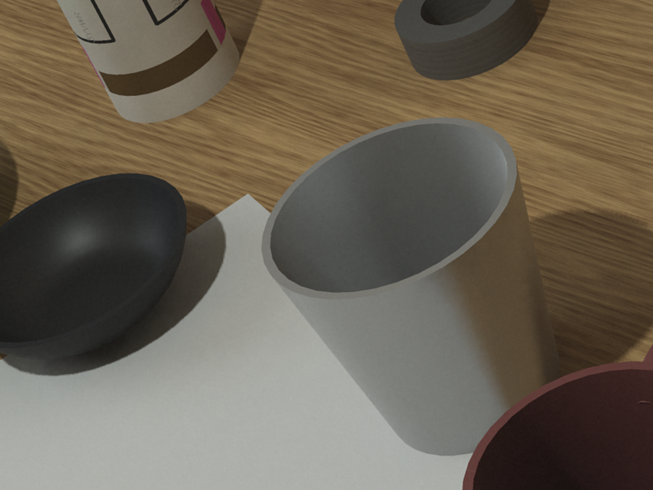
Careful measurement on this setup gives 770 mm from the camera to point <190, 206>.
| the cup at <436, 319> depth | 588 mm. |
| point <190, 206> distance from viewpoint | 770 mm. |
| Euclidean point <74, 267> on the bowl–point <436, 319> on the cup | 205 mm. |
